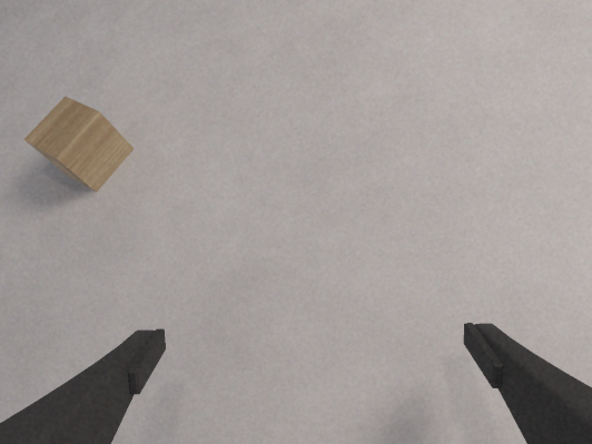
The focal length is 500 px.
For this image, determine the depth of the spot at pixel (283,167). About 21.1 cm from the camera.
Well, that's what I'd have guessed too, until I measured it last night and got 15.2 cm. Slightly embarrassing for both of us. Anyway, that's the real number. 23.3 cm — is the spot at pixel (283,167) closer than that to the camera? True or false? true
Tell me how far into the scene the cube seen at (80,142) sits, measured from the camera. That's 15.9 cm.
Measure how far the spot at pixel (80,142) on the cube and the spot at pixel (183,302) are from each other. 6.3 cm
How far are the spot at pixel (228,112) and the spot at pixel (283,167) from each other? It comes to 3.4 cm.
